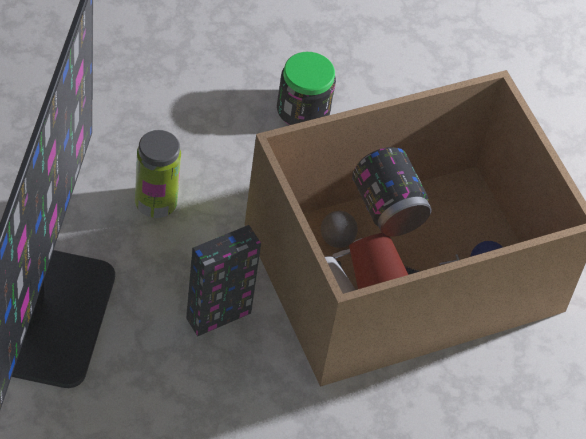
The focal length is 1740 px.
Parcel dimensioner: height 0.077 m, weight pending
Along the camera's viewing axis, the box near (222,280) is 2.43 m out.
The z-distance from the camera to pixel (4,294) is 2.16 m.
